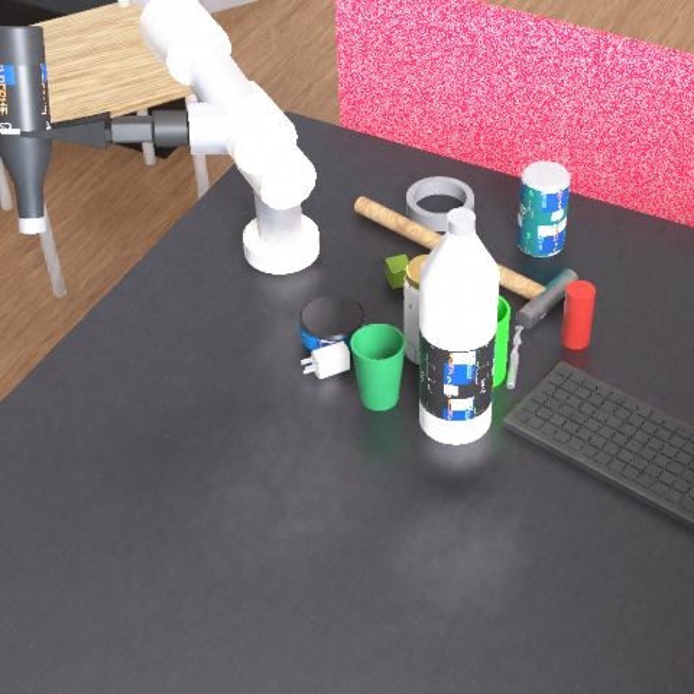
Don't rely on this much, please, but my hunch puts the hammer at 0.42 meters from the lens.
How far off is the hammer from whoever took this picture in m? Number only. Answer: 1.78
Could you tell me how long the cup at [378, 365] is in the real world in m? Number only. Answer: 0.1
